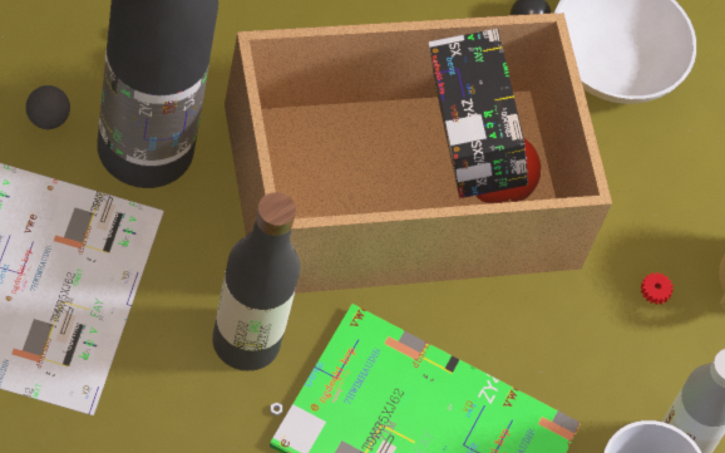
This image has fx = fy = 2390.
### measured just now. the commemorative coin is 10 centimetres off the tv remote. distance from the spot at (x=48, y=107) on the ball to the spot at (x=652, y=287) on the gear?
Around 57 centimetres.

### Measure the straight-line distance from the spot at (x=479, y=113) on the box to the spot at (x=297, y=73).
Around 19 centimetres.

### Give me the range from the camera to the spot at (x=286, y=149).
Around 218 centimetres.

